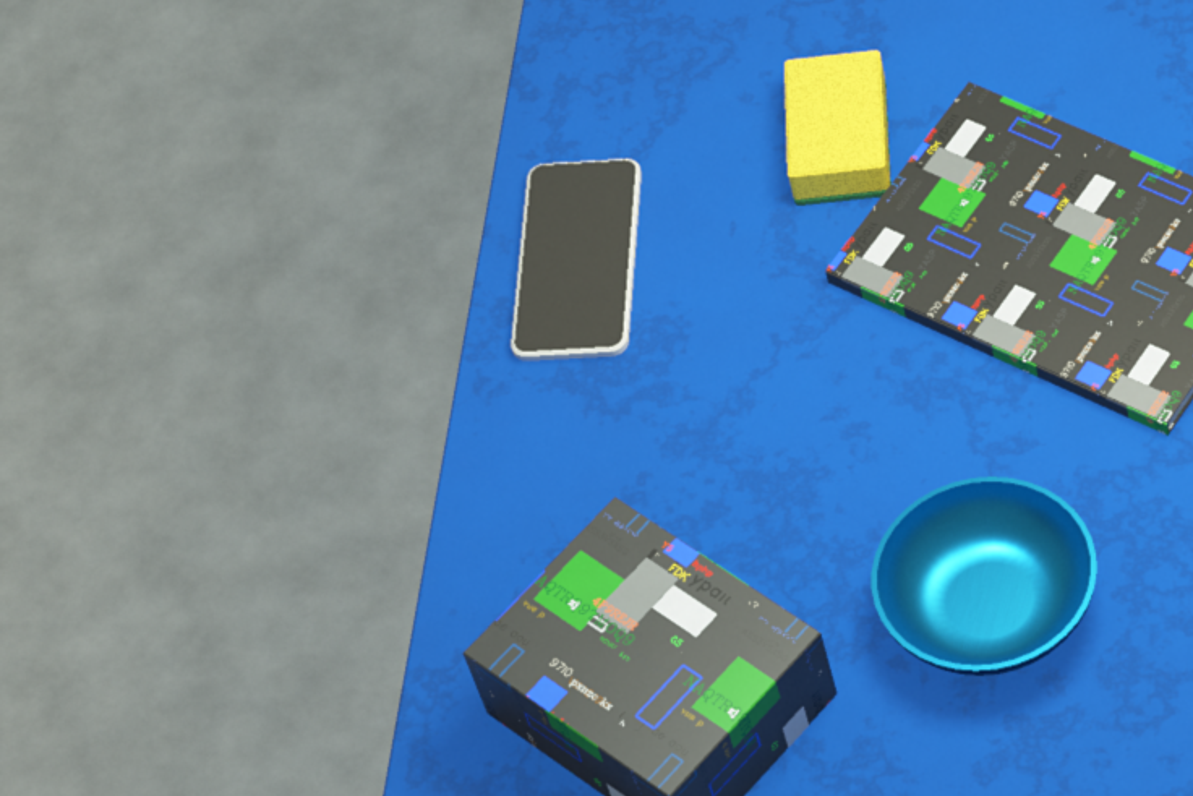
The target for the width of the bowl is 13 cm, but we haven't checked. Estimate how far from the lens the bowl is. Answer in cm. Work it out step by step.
Actual size: about 12.6 cm
Edge pixels: (872, 576), (1094, 576)
Size in the image = 1094 - 872 = 222 px
Focal length: about 4180 px
Distance from the camera = focal length * actual size / size in the image = 4180 * 12.6 / 222 = 237.2 cm
